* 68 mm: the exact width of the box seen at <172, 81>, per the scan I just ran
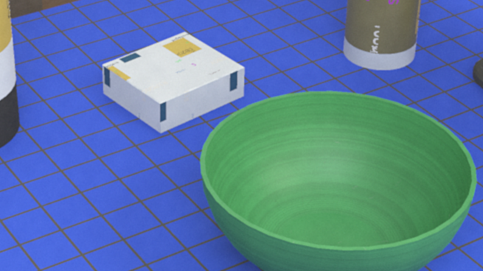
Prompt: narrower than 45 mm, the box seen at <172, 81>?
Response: no

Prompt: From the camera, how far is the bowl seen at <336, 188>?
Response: 617 mm

